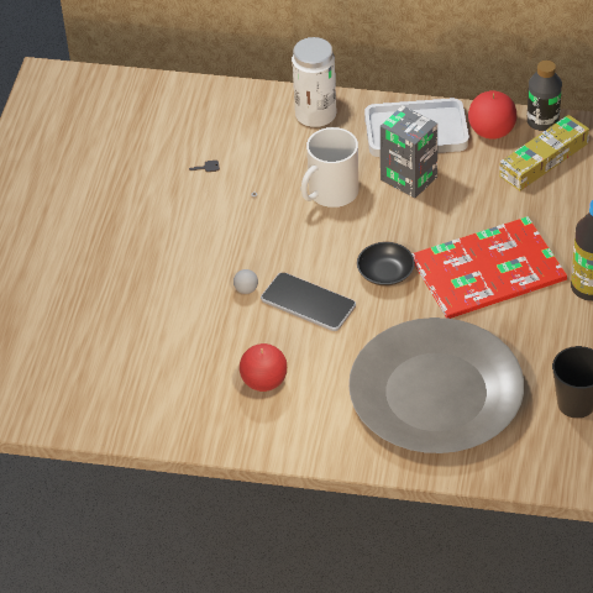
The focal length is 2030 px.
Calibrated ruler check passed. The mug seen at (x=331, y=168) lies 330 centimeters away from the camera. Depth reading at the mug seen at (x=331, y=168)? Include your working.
Distance from the camera = 330.0 cm (as stated)
There's nothing to calculate: the depth is 330.0 cm.
